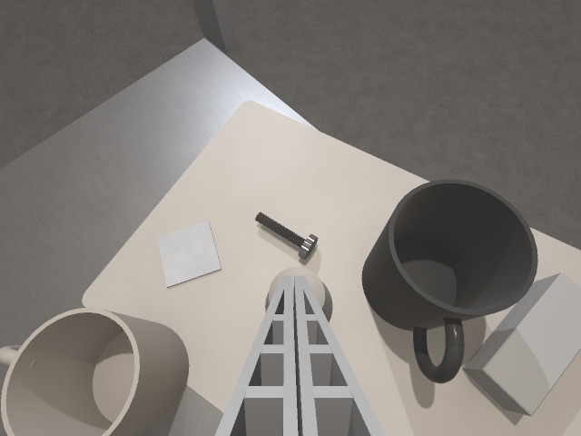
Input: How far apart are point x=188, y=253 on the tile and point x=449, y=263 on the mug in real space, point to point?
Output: roughly 24.2 cm
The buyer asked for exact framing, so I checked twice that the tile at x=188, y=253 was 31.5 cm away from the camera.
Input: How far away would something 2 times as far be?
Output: 63 cm
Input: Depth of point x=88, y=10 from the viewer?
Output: roughly 160.9 cm
